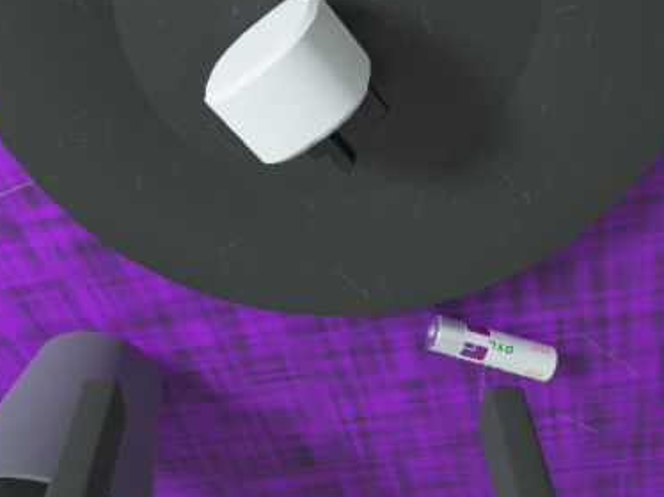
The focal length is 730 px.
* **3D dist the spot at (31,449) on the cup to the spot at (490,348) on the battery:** 0.17 meters
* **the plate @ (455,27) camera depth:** 0.22 meters
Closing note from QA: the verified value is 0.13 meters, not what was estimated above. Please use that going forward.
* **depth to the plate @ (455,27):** 0.13 meters
